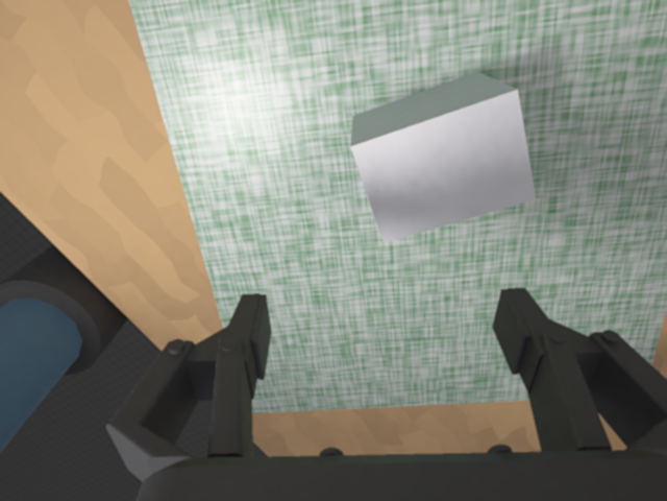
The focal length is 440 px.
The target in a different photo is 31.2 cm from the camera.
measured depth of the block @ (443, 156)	20.5 cm
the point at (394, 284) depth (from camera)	32.4 cm
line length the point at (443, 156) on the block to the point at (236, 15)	14.4 cm
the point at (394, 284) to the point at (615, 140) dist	16.5 cm
